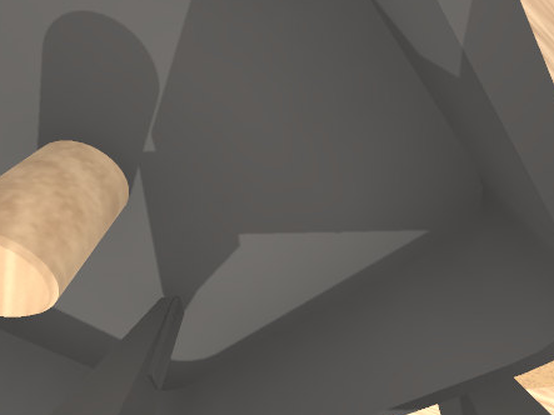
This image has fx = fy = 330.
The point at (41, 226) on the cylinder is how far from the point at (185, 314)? 77 millimeters
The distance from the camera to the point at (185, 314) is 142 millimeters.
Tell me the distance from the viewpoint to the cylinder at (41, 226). 72 millimeters
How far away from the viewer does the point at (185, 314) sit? 142 millimeters
